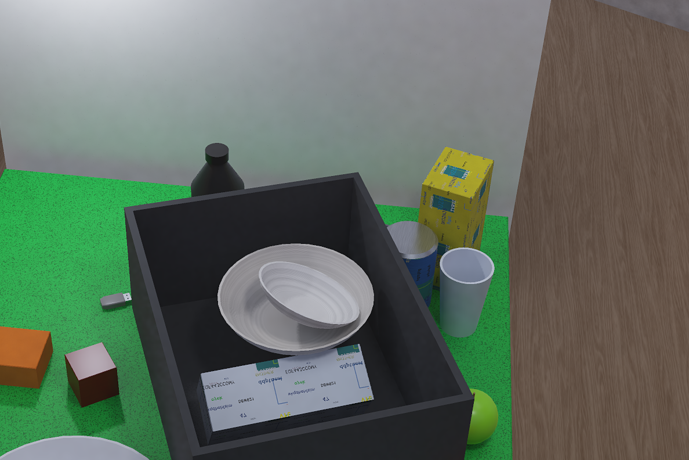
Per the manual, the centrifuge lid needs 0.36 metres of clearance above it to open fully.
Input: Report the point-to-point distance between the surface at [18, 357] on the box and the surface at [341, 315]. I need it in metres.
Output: 0.39
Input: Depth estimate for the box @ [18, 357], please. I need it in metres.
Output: 1.5
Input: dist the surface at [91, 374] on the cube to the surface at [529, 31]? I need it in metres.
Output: 0.72
